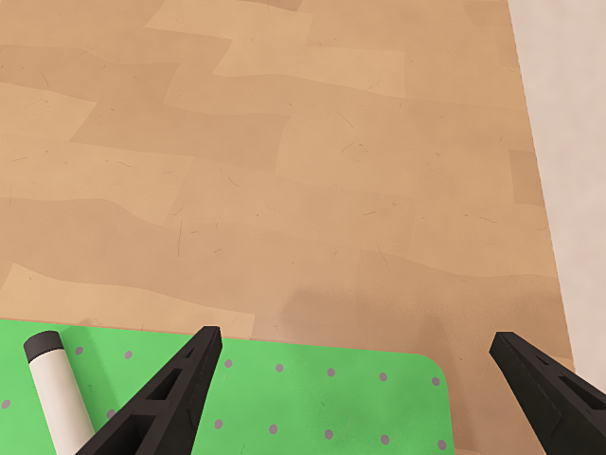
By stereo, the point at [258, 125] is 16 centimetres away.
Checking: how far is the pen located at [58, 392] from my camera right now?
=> Approx. 9.8 centimetres.
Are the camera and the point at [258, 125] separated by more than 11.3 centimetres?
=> Yes.
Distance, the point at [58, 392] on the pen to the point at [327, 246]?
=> Approx. 10.8 centimetres.
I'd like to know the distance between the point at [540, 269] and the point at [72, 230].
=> Approx. 20.7 centimetres.
